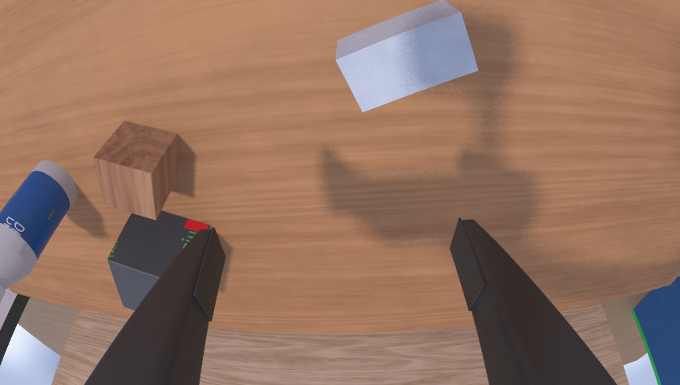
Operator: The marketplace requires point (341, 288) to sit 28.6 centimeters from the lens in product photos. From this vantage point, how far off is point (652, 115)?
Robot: 18.6 centimeters
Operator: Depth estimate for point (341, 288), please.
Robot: 33.7 centimeters
